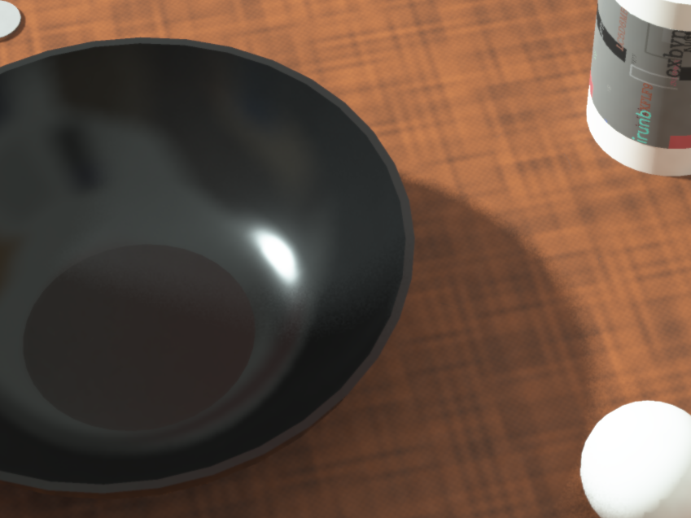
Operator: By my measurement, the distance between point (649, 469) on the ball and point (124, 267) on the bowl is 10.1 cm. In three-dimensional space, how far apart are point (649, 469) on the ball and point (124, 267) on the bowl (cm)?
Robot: 10.1 cm.
